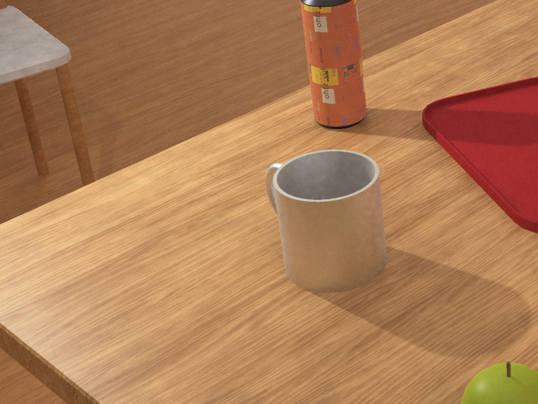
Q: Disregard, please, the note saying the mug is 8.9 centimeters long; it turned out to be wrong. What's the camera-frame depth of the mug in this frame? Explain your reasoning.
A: Actual span ≈ 11.5 cm
Opposite edges: (317, 151), (341, 291)
Span in the image = √((341 − 317)² + (291 − 151)²) = 142 px
Focal length ≈ 1130 px
Depth = focal length × actual span ÷ span in the image = 1130 × 11.5 ÷ 142 = 91.5 cm
